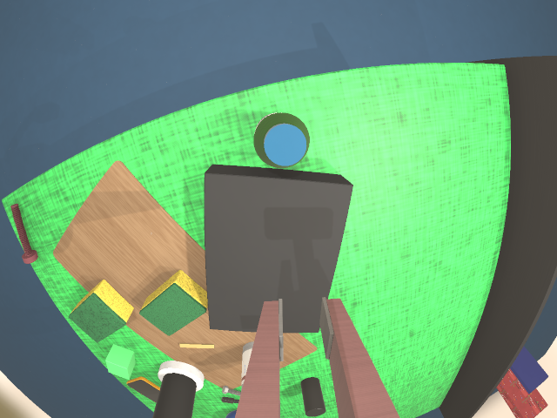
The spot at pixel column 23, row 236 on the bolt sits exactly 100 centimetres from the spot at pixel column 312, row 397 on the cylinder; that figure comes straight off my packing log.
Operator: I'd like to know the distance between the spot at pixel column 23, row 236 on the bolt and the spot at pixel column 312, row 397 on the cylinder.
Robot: That's given as 100 centimetres.
